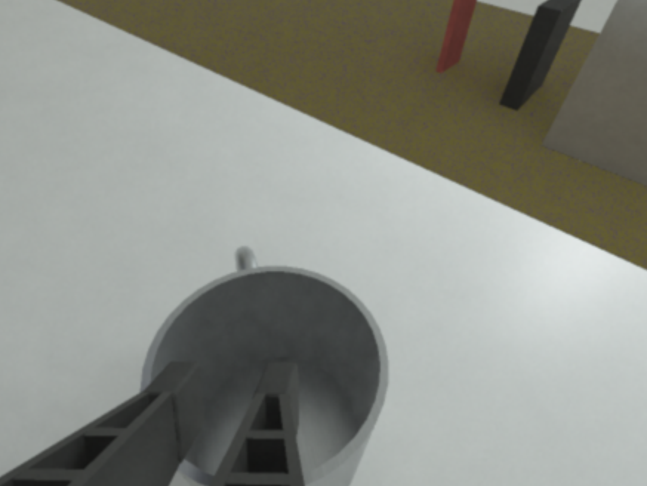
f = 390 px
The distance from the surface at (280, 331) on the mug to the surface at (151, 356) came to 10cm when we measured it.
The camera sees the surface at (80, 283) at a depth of 34cm.
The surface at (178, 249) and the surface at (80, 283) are 8cm apart.
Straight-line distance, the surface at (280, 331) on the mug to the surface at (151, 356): 10cm.
